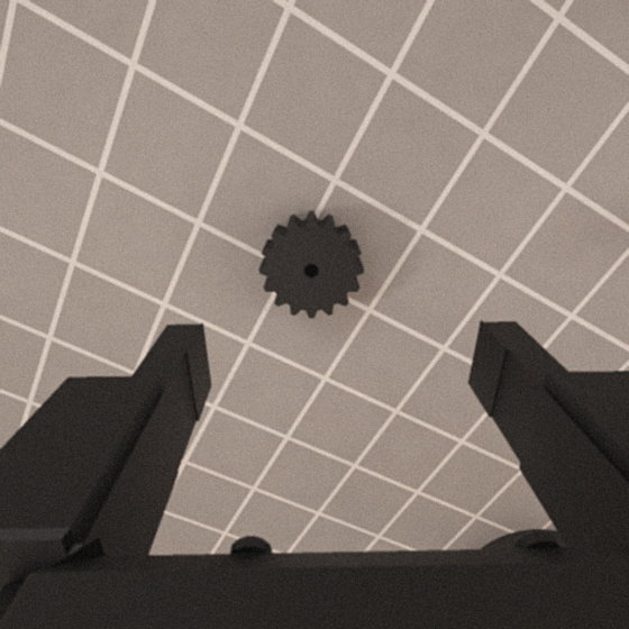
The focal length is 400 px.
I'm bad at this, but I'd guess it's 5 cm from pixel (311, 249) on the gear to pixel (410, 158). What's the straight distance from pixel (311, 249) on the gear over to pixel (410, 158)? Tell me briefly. Roughly 6.2 cm in a straight line.
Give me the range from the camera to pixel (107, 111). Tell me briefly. 17.7 cm or so.
